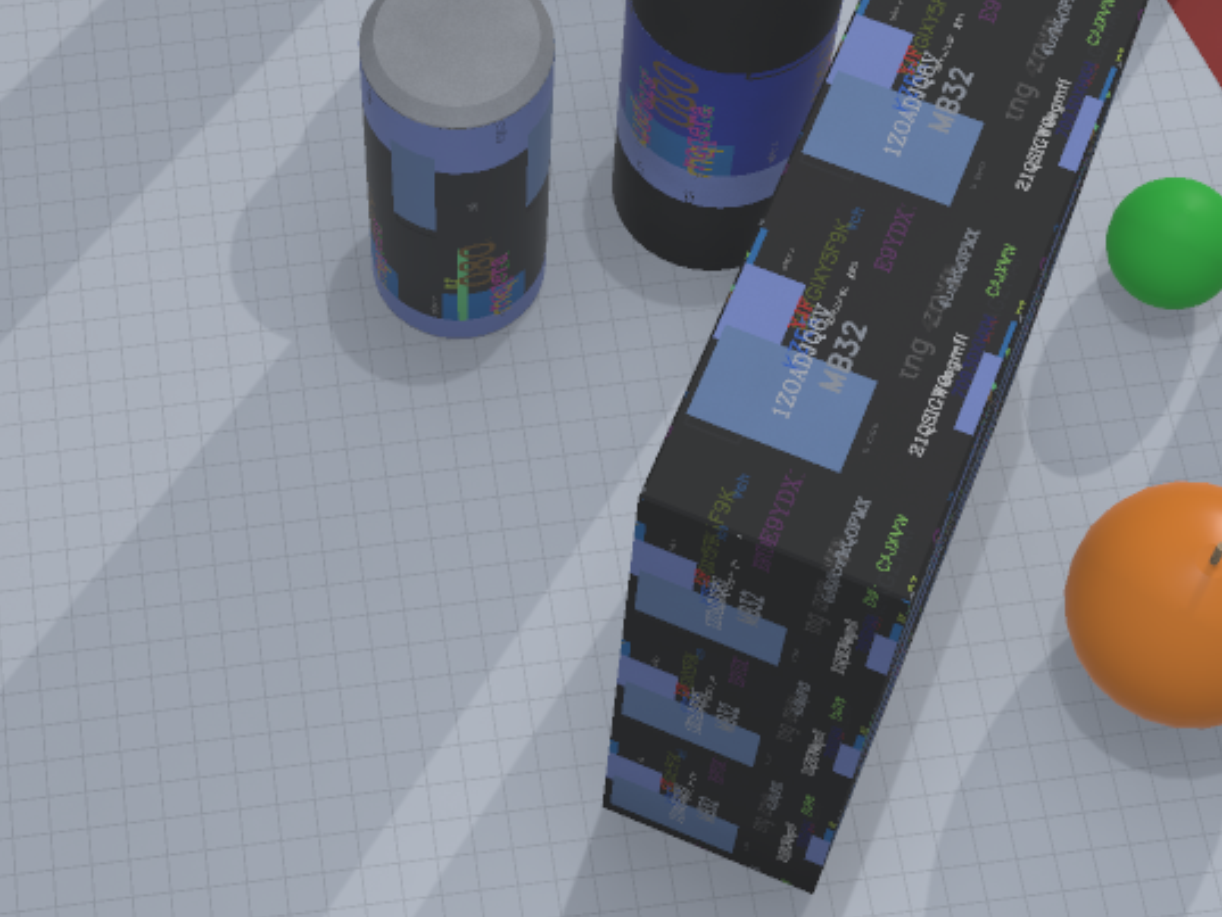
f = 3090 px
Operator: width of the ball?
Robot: Roughly 39 mm.
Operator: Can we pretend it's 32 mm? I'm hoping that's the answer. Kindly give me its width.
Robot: Roughly 39 mm.
